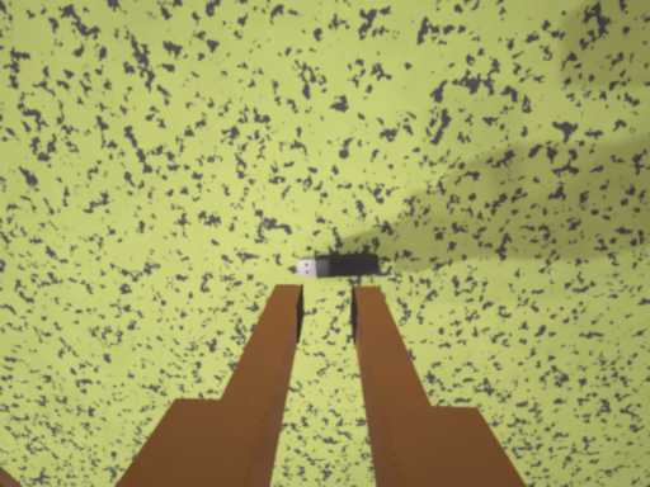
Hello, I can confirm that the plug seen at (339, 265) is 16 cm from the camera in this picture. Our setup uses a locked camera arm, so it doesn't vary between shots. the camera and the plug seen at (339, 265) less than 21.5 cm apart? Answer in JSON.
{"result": true}
